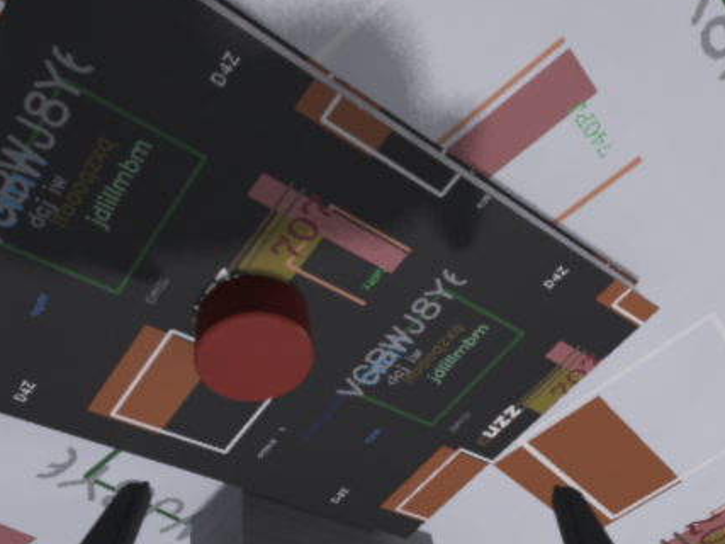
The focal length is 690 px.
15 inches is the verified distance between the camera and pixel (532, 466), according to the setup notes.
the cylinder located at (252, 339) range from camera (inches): 9.4
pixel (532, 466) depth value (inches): 15
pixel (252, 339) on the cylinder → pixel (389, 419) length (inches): 3.8
